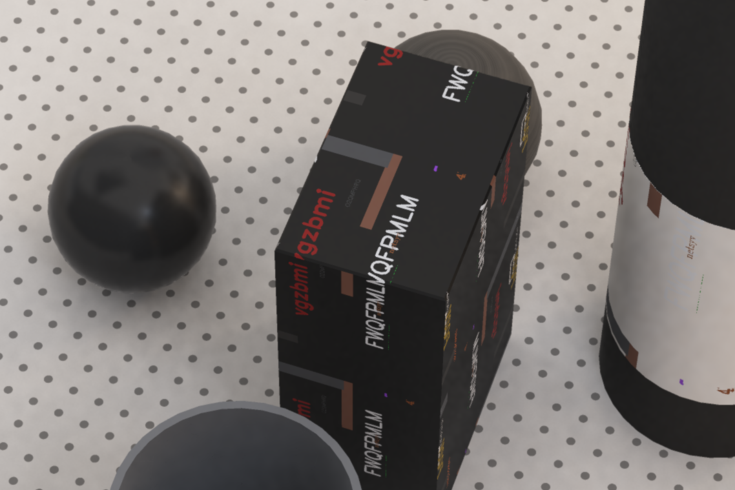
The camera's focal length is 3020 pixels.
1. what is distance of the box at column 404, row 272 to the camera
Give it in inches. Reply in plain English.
The box at column 404, row 272 has a depth from the camera of 40.3 inches.
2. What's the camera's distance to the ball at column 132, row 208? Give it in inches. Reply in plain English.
In camera coordinates, the ball at column 132, row 208 has a depth of 45.8 inches.
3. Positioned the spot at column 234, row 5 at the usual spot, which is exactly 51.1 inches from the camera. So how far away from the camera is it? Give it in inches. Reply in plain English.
The camera is separated from the spot at column 234, row 5 by 51.1 inches.
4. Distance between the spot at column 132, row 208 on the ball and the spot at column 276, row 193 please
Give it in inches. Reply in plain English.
A straight line from the spot at column 132, row 208 on the ball to the spot at column 276, row 193 would be 3.8 inches long.
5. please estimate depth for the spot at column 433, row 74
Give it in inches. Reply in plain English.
The distance between the lens and the spot at column 433, row 74 is 42.1 inches.
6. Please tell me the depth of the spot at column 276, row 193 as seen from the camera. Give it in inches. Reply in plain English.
The z-distance from the camera to the spot at column 276, row 193 is 48.9 inches.
